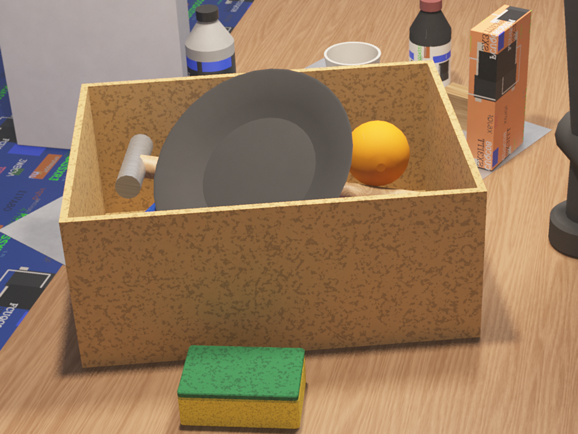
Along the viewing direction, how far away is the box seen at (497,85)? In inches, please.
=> 58.3 inches
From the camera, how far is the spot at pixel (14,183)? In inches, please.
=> 110.7 inches
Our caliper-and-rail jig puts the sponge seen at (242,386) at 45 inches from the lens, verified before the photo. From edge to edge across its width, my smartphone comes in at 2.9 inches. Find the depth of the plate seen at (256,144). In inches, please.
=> 51.8 inches
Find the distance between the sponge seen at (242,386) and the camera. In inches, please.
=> 45 inches
